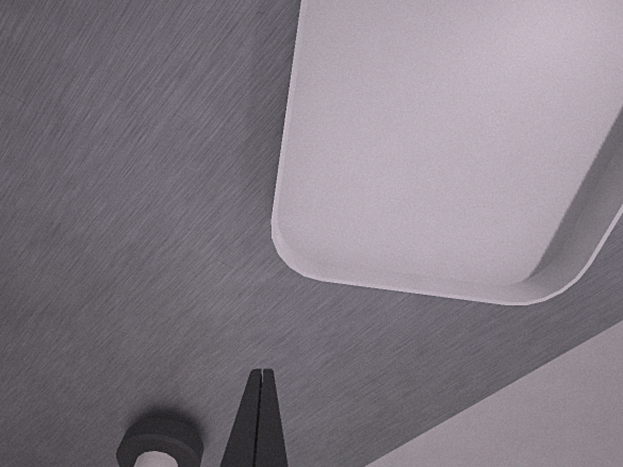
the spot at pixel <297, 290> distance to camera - 27.3 centimetres
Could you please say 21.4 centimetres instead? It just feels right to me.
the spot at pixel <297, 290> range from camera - 27.3 centimetres
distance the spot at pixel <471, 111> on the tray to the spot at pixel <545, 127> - 5.3 centimetres
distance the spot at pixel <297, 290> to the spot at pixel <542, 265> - 19.9 centimetres
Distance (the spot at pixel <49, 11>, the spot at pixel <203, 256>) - 18.7 centimetres
